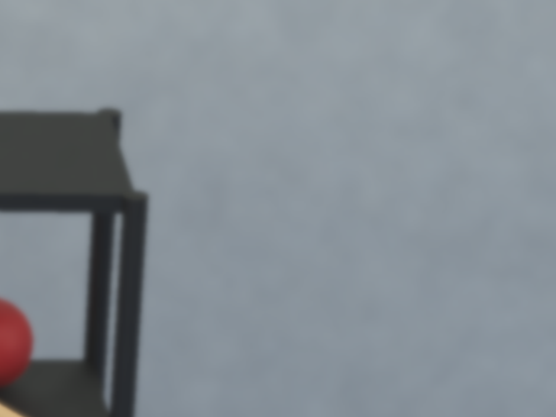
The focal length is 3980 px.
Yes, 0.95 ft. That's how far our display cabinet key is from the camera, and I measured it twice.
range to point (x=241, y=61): 11.9 ft
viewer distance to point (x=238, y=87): 11.9 ft
